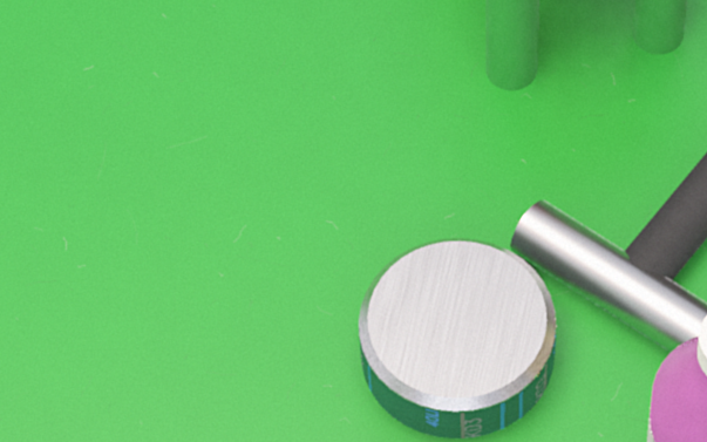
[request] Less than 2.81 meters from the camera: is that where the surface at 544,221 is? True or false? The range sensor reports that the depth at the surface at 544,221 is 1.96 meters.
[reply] true
